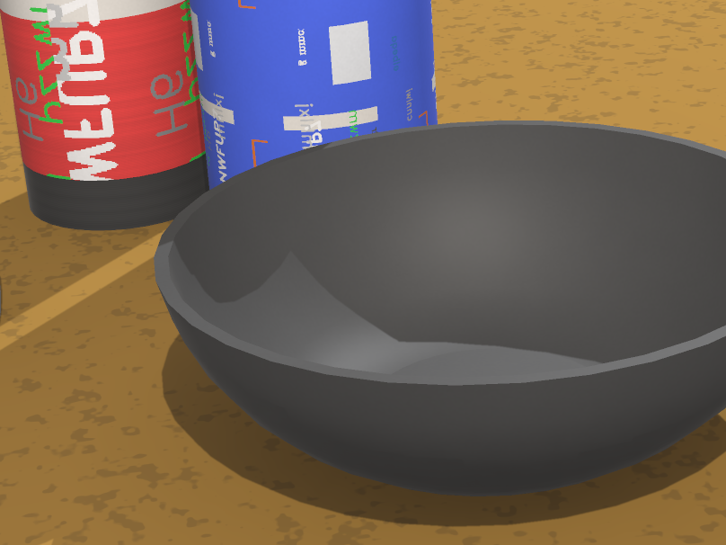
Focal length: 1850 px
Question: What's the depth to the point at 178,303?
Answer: 36.2 centimetres

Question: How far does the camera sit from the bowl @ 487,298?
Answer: 43.8 centimetres

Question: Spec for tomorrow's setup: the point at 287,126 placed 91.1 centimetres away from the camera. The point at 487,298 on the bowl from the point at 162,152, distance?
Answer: 11.9 centimetres

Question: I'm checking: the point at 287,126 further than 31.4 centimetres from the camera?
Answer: yes

